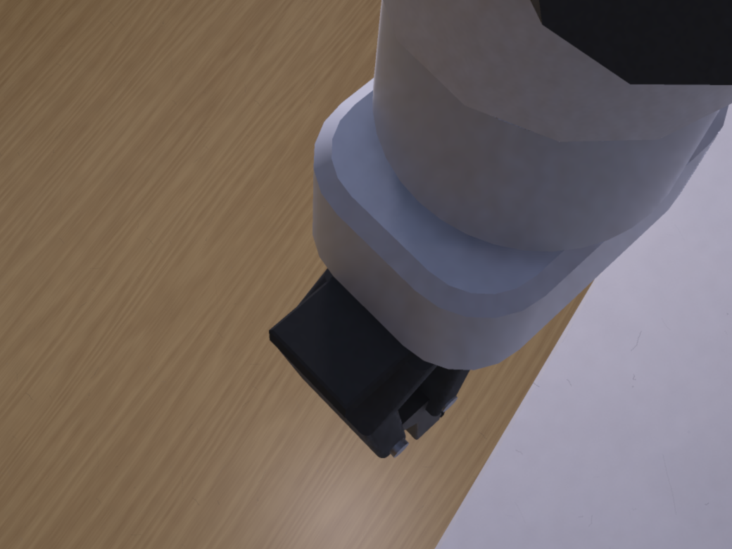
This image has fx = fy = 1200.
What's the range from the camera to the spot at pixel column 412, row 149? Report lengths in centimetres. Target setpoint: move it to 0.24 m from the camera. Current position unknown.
Approximately 17.7 centimeters.

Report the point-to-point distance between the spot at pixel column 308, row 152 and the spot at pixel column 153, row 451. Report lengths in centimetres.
Approximately 37.9 centimeters.

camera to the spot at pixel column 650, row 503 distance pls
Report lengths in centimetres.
Approximately 55.2 centimeters.

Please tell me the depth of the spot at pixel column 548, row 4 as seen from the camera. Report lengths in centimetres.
Approximately 8.9 centimeters.

